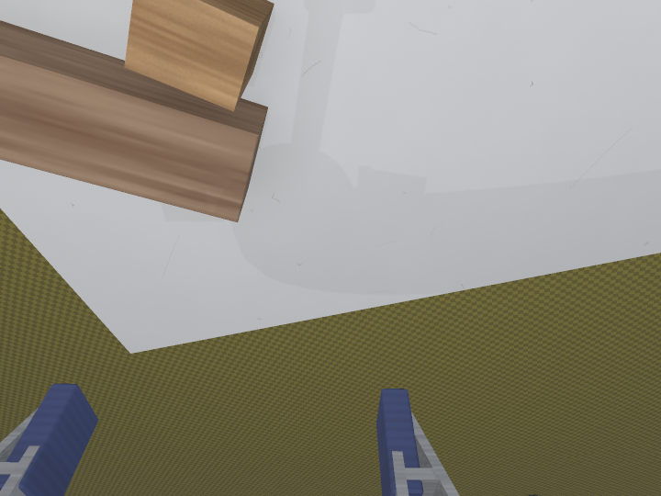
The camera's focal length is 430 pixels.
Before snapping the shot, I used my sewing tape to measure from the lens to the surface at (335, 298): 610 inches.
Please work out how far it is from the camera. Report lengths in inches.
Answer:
It looks closer to 12.8 inches, so I'd double-check that 610 inches.
